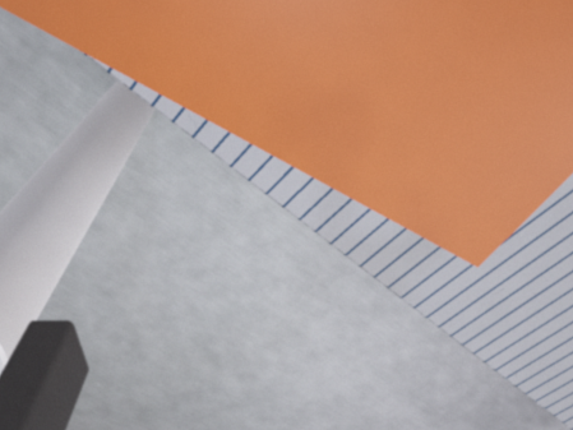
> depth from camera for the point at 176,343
51.5 in, roughly.
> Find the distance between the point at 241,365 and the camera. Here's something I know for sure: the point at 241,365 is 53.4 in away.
You said it's 53.4 in.
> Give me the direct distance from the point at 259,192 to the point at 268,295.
11.4 in
